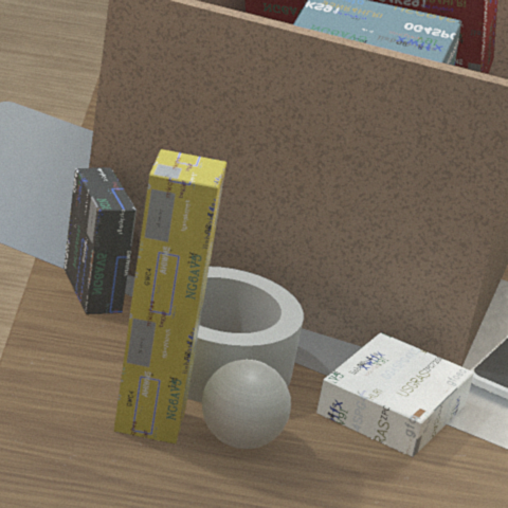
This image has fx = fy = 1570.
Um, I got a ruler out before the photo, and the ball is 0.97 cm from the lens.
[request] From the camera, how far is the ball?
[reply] That 0.97 cm doesn't fit this picture. I'd estimate 0.973 meters.
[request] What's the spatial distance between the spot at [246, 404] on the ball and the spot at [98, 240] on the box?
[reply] Estimated: 0.191 meters.
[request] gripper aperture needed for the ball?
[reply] Around 0.055 meters, I'd say.
